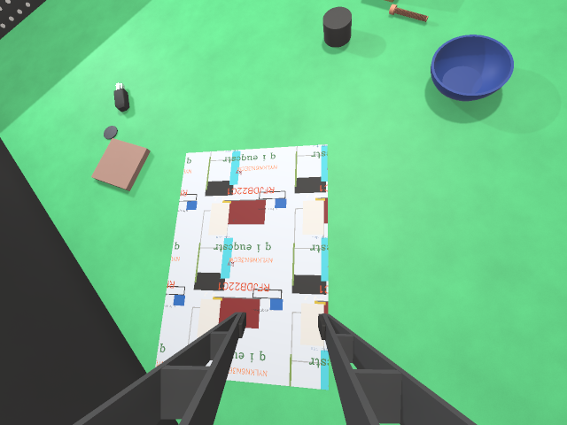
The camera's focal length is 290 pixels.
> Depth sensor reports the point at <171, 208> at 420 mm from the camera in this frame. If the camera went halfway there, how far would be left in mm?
210
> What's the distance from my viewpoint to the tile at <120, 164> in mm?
449
